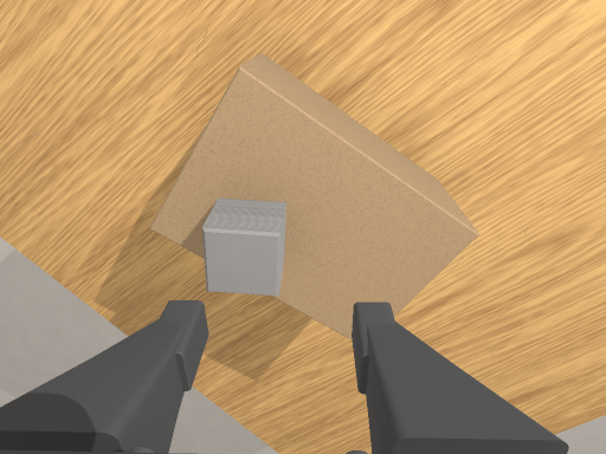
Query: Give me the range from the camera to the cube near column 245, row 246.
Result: 16.1 cm.
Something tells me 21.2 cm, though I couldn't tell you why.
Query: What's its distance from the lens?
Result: 16.1 cm.
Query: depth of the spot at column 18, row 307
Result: 134.2 cm.
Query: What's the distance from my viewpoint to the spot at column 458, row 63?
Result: 22.4 cm.
